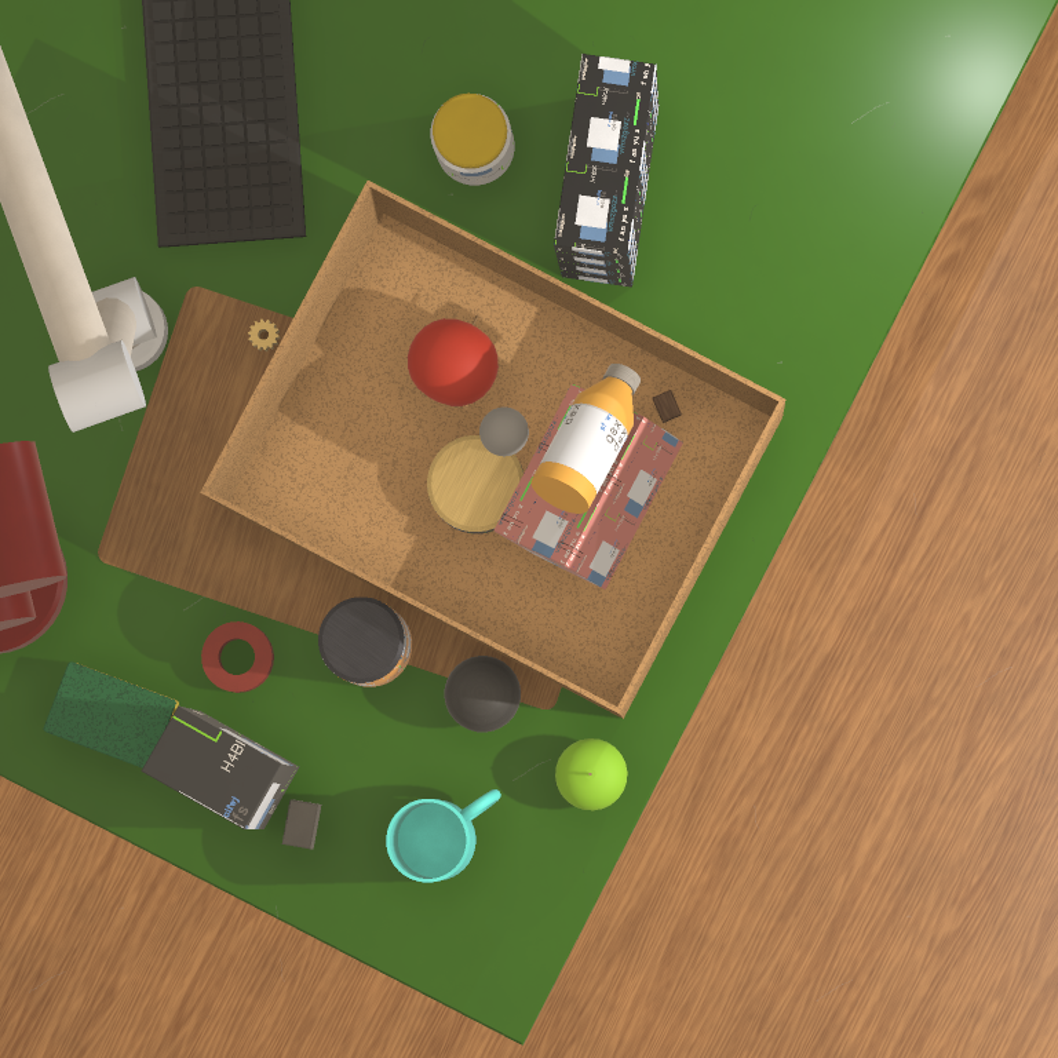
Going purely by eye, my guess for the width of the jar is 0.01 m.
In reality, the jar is 0.07 m wide.
